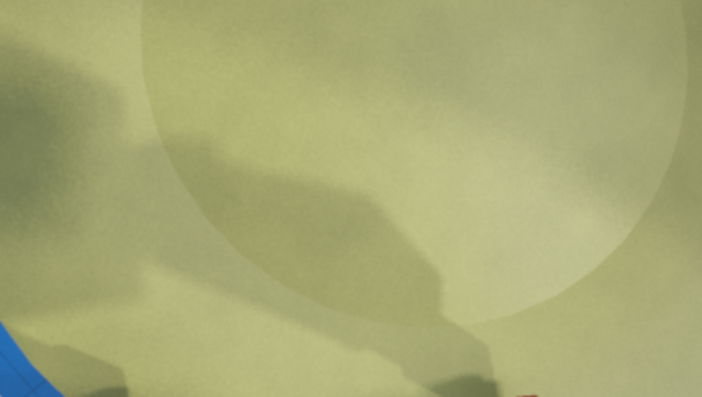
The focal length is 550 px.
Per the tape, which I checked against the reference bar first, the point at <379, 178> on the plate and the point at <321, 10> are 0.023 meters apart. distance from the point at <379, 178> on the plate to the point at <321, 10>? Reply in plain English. Measured in 3D, the distance from the point at <379, 178> on the plate to the point at <321, 10> is 0.023 meters.
